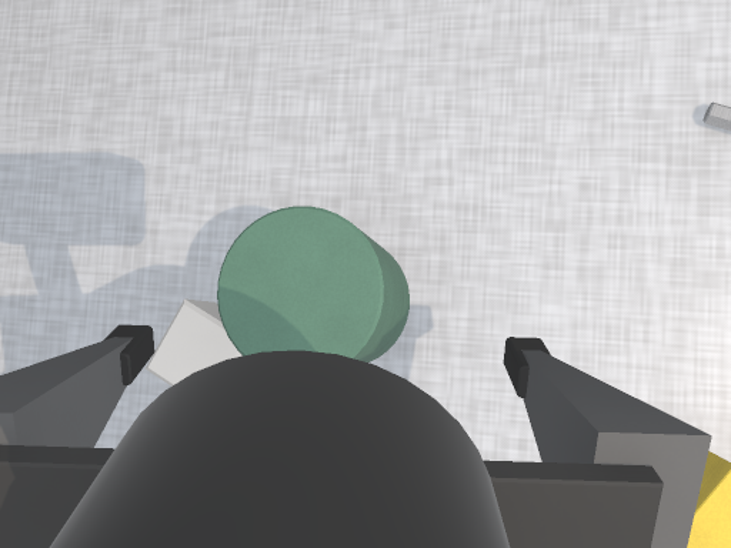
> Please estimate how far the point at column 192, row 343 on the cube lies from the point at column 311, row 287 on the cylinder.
6.7 centimeters
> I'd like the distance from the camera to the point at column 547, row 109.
24.7 centimeters
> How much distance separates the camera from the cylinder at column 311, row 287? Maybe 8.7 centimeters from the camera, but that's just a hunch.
19.1 centimeters
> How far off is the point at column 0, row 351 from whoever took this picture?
28.2 centimeters
